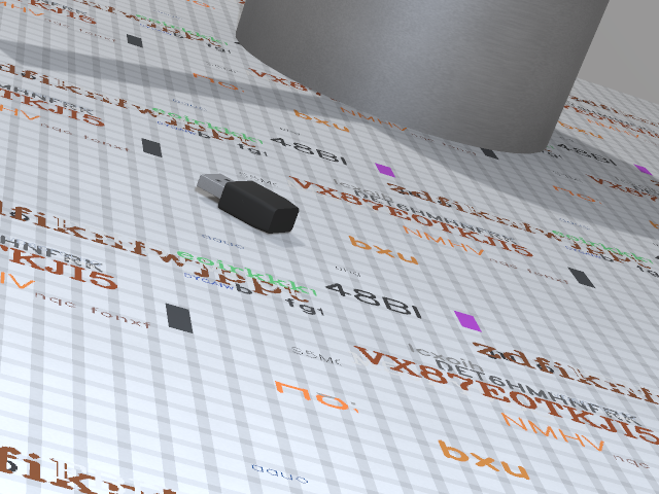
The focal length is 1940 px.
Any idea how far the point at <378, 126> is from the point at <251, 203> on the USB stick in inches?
9.1
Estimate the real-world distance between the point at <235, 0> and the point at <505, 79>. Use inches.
8.3
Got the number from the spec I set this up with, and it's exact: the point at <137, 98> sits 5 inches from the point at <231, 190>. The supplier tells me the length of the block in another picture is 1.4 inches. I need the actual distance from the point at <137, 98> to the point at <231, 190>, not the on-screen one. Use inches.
5
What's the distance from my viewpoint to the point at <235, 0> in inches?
41.5
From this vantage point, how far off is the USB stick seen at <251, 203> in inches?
25.7
